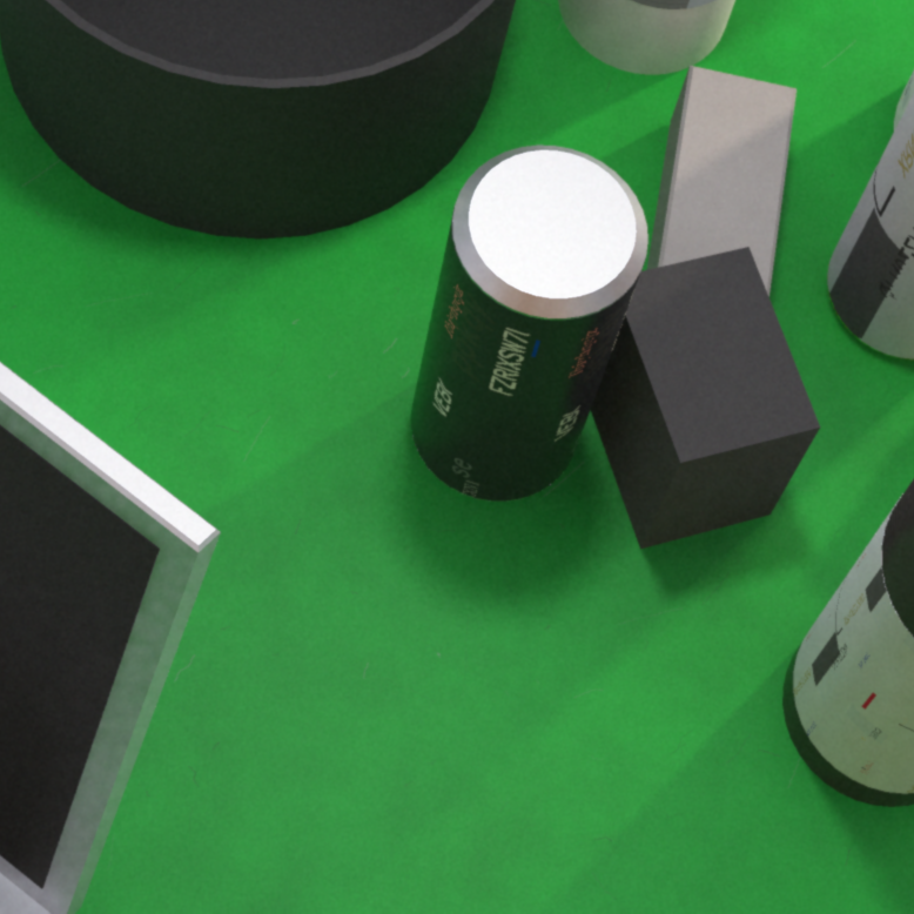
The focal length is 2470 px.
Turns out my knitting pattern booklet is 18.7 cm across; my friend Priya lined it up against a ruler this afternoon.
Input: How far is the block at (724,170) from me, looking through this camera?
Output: About 79.2 cm from the camera.
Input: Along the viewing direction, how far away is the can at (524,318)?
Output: It's roughly 65.4 cm from the lens.
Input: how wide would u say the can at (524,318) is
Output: It's about 5.1 cm across.
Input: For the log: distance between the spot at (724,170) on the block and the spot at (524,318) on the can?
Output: Roughly 15.7 cm.
